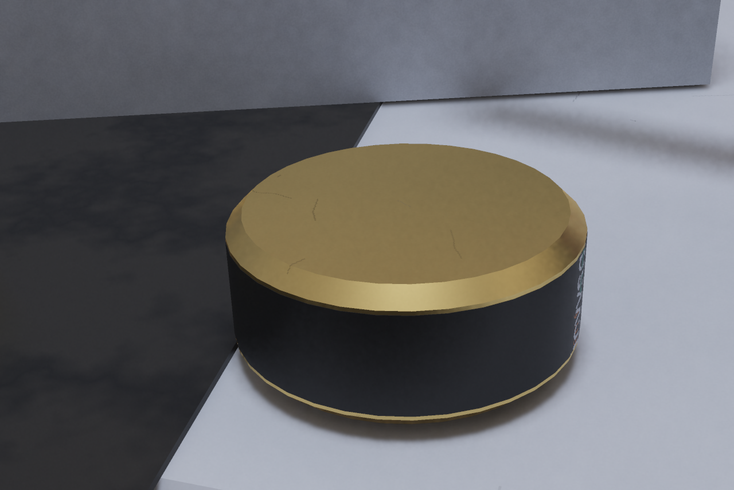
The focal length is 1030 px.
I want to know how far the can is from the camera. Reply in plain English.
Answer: The z-distance from the camera to the can is 21 cm.
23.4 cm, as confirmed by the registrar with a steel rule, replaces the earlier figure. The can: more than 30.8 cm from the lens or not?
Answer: no
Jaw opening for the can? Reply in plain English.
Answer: In reality, the can is 8.9 cm wide.
